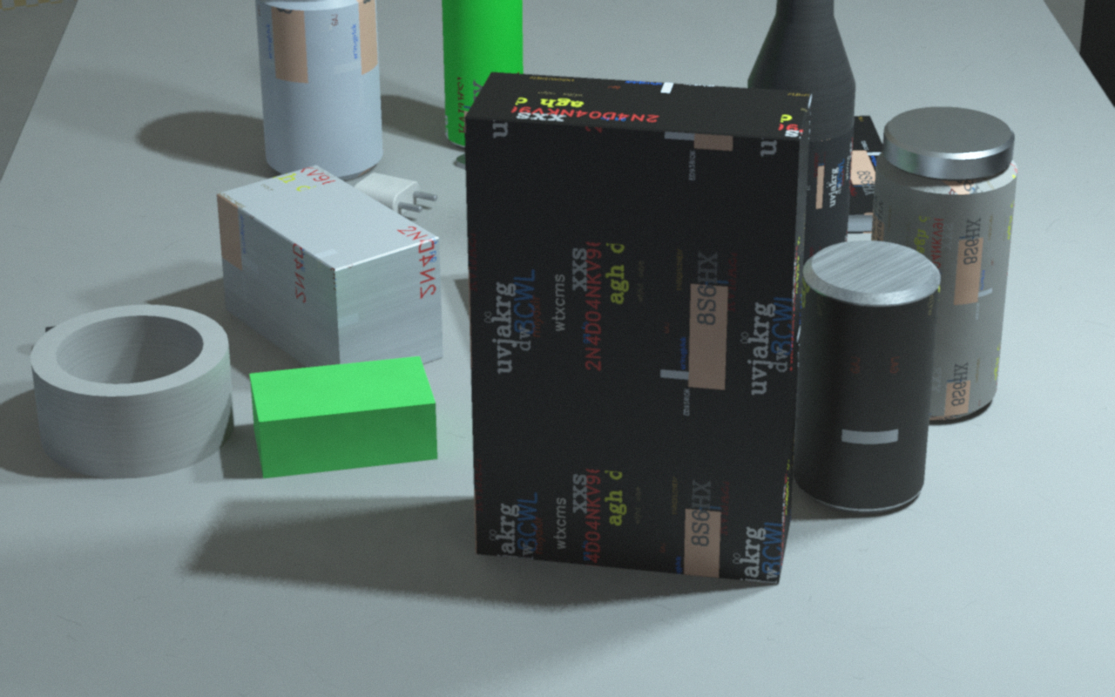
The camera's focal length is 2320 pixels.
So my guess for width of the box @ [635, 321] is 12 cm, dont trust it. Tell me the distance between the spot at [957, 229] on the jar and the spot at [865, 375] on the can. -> 11.1 cm
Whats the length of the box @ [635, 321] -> 23.3 cm
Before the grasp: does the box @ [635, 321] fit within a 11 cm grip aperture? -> nope
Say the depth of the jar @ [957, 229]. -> 117.4 cm
